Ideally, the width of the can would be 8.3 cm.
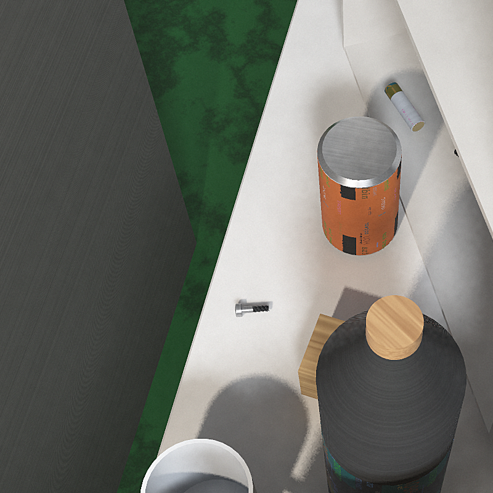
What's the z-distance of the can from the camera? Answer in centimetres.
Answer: 80.6 cm
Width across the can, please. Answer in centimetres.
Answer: 6.3 cm
